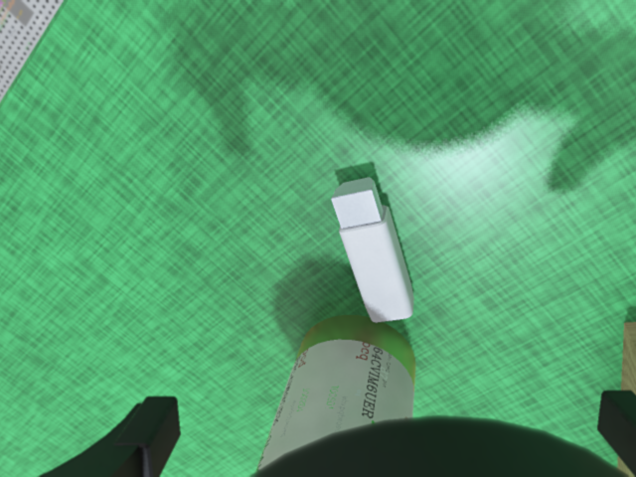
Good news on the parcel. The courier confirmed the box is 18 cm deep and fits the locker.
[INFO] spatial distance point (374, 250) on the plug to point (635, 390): 10.6 cm
